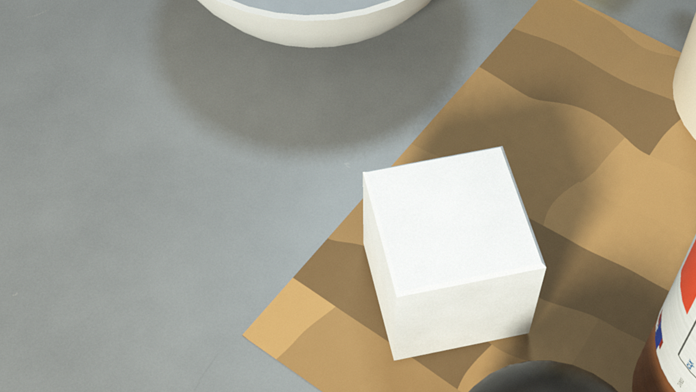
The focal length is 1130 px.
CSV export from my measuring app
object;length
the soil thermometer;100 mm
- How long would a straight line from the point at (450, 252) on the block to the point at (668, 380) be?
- Taking depth into account, the point at (450, 252) on the block and the point at (668, 380) are 82 mm apart.
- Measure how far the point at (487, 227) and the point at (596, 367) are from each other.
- The Euclidean distance from the point at (487, 227) to the point at (596, 367) measures 73 mm.
